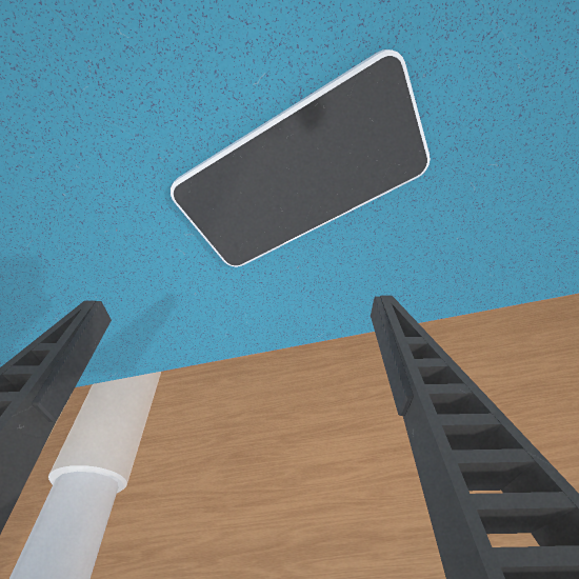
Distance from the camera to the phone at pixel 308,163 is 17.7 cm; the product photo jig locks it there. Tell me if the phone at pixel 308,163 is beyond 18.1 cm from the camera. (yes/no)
No.
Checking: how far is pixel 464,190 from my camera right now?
Approximately 20 cm.
